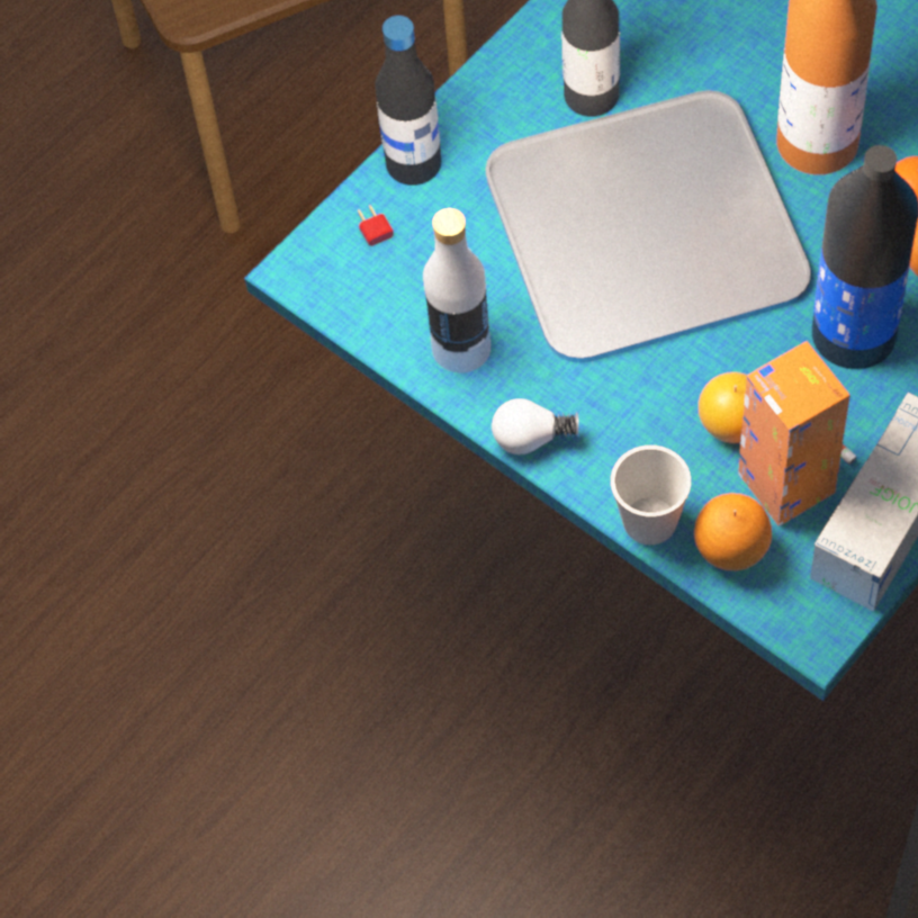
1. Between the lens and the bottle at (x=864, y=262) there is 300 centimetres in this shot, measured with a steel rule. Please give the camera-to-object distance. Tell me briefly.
That's given as 300 centimetres.
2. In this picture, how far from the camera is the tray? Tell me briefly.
330 centimetres.
